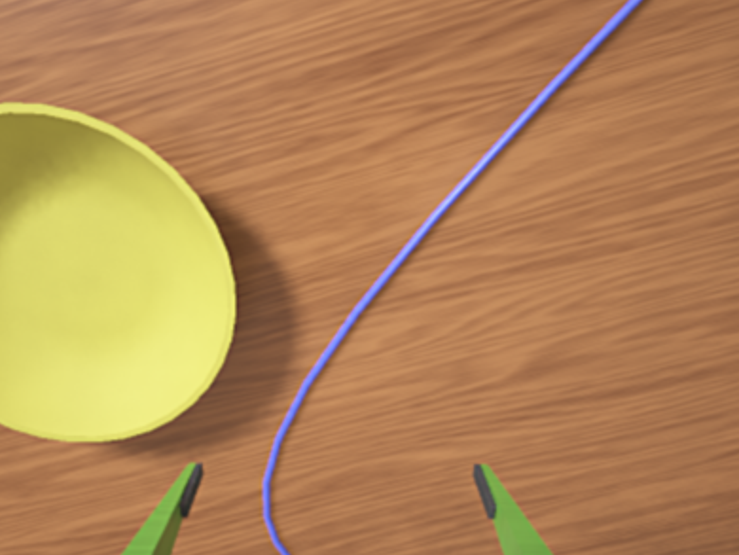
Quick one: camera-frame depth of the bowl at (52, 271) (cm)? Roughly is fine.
around 22 cm
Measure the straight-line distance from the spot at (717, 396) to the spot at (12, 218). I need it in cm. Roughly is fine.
around 36 cm
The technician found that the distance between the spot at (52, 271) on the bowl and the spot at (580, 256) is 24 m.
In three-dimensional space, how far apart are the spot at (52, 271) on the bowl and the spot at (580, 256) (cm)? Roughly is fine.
24 m can't be right. It looks like about 24 cm.
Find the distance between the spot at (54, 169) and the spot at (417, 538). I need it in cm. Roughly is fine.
around 27 cm
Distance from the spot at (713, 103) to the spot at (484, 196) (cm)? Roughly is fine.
around 10 cm
